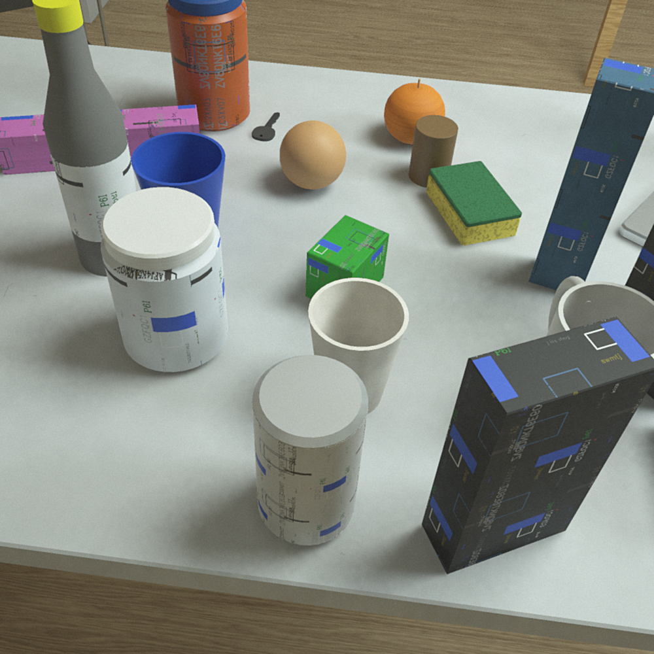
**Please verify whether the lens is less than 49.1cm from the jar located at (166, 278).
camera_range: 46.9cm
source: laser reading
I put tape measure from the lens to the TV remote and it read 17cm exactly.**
yes

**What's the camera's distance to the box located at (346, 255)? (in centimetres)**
56.4cm

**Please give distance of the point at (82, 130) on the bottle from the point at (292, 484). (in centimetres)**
29.1cm

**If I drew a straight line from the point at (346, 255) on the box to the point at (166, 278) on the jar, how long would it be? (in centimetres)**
15.4cm

